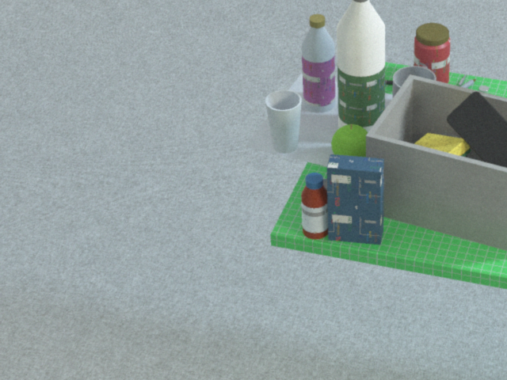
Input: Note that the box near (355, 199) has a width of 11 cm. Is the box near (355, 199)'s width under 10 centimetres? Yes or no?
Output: No
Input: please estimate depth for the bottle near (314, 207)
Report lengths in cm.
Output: 291
